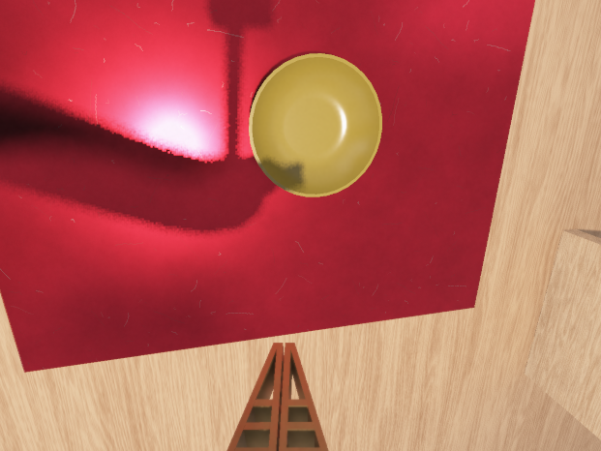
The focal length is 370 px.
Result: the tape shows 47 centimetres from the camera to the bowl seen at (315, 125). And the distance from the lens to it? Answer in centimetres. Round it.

47 centimetres

